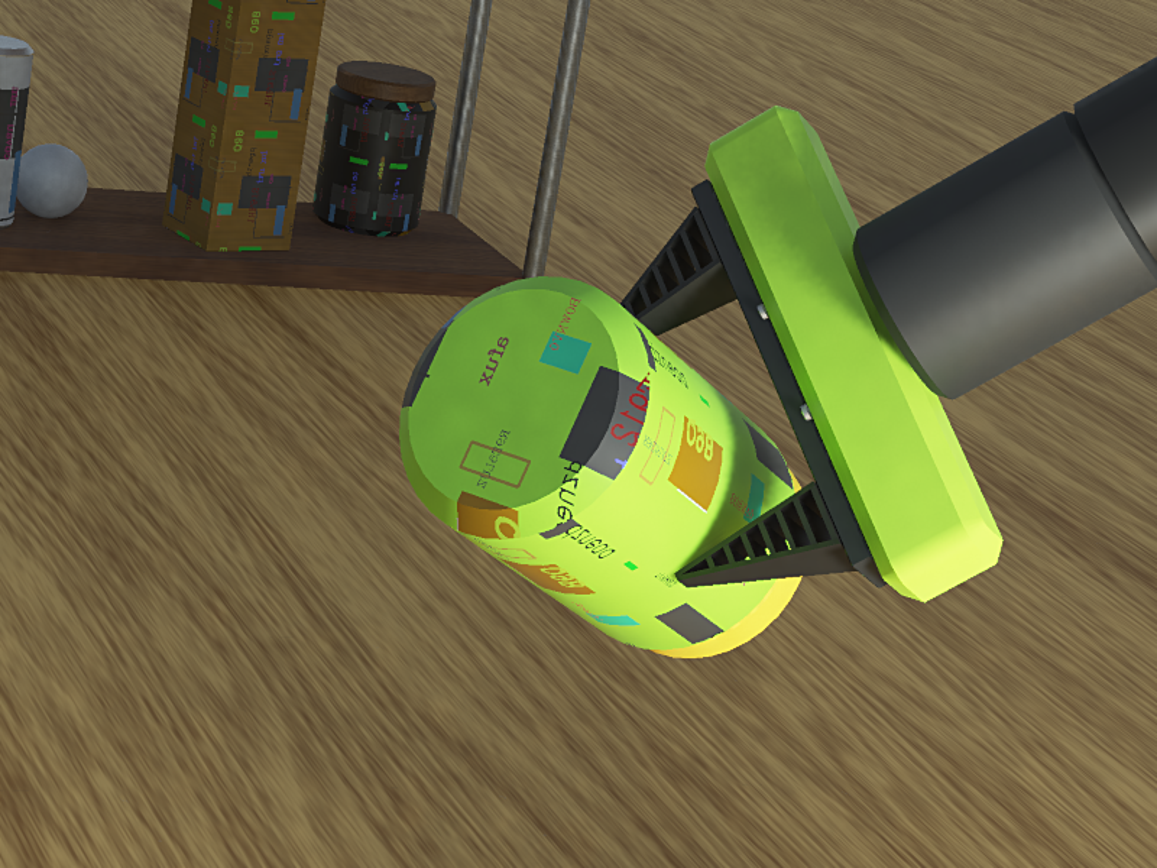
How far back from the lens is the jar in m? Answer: 0.861 m.
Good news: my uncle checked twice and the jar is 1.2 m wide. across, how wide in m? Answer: 1.2 m can't be right. It looks like about 0.072 m.
